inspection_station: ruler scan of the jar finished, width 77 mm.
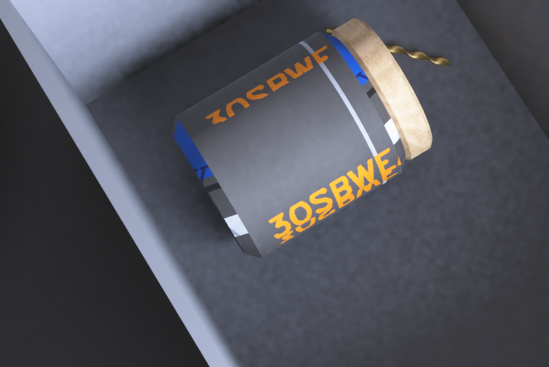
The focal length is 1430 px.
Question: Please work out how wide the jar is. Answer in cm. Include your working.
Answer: Real span = 7.7 cm (given)
So the width is 7.7 cm.
